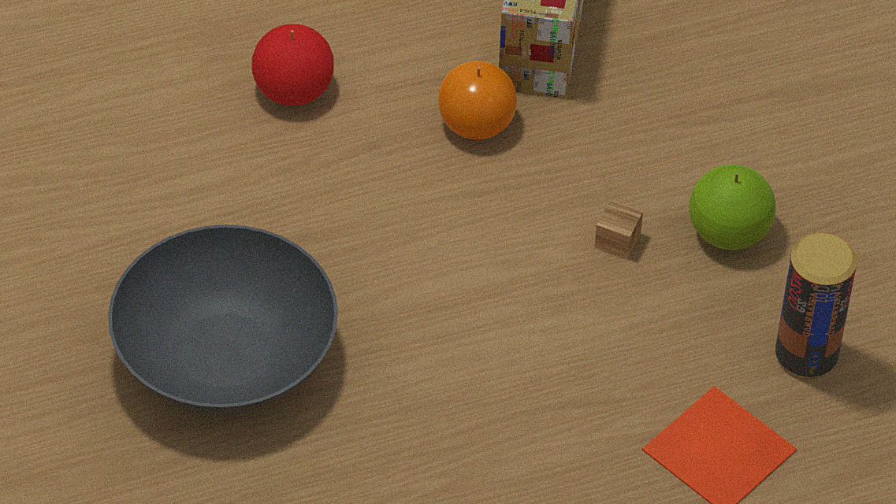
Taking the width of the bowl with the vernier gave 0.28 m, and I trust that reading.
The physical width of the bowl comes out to 0.28 m.
